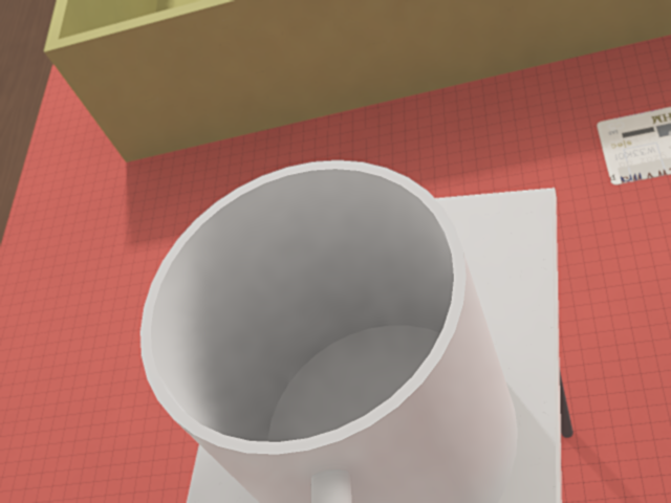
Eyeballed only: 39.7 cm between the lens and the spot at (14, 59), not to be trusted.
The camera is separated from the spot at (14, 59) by 220.6 cm.
